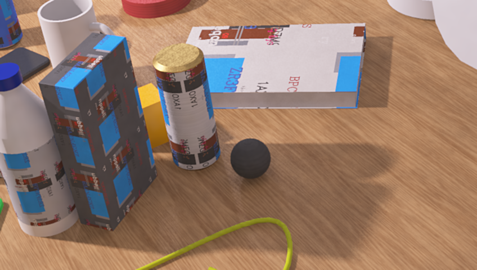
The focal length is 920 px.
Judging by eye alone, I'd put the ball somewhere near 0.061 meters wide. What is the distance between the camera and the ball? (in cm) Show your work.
True span ~ 4.2 cm
Opposite edges: (230, 158), (270, 158)
Span in pixels = 270 - 230 = 40 px
Distance = focal length * true span / span in pixels = 920 * 4.2 / 40 = 96.6 cm
